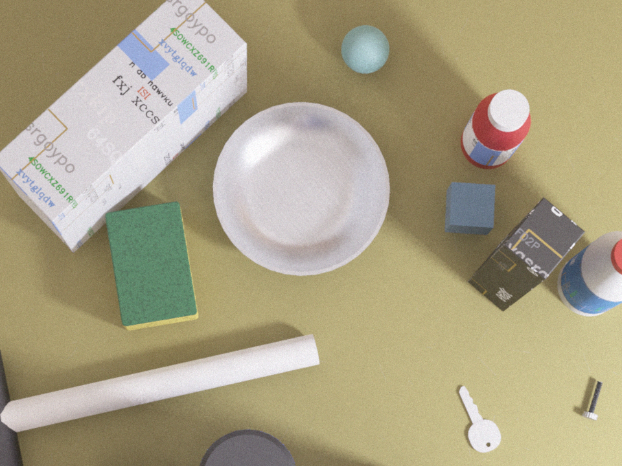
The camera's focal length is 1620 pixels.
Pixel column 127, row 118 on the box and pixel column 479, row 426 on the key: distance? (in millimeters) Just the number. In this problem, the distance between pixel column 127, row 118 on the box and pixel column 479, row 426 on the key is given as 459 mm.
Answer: 459
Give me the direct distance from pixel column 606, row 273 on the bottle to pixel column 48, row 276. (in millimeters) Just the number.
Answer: 541
